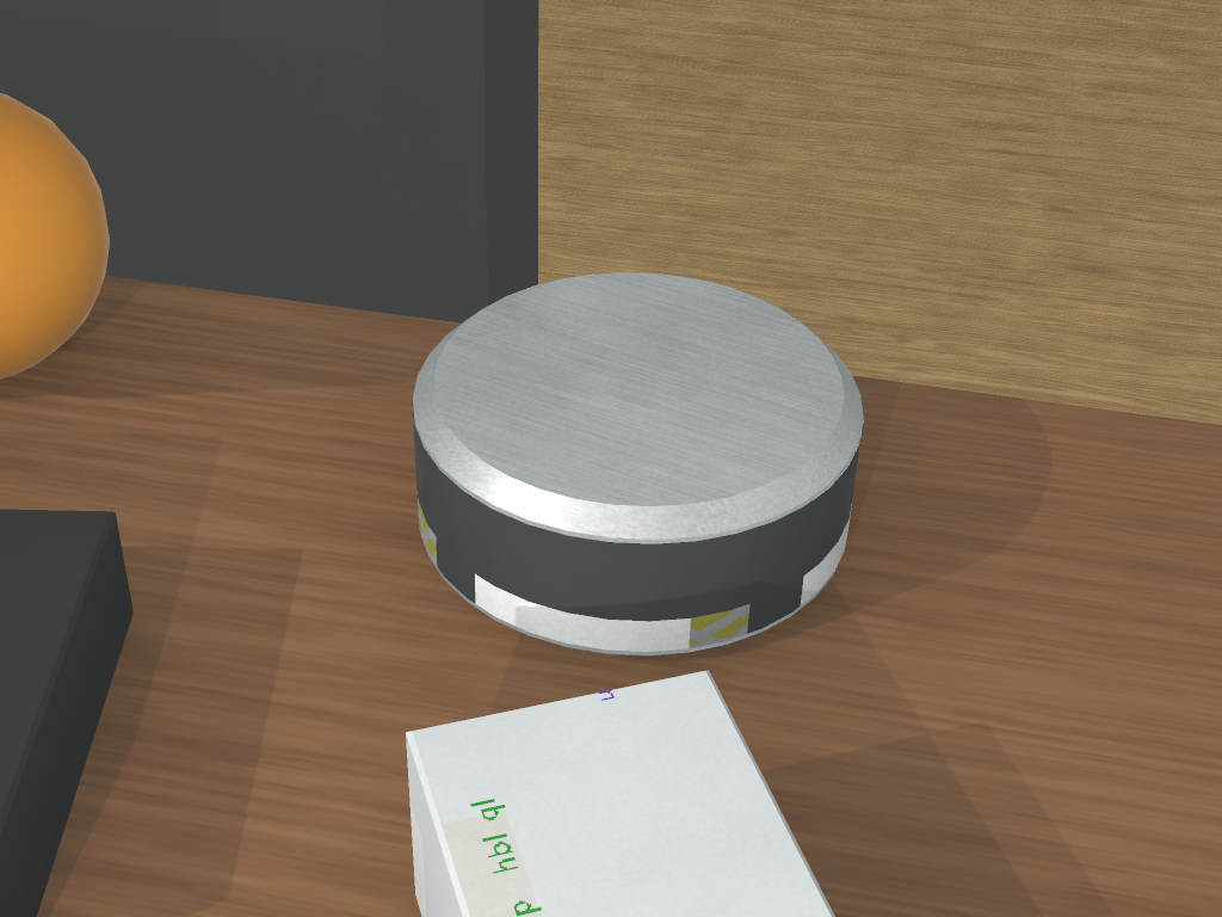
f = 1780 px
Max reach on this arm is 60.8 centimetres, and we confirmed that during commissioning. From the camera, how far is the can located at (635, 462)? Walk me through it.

Physical span ≈ 8.1 cm
Edge pixels: (415, 464), (857, 464)
Apparent span = 857 - 415 = 442 px
Depth = focal length × physical span / apparent span = 1780 × 8.1 / 442 = 32.6 cm
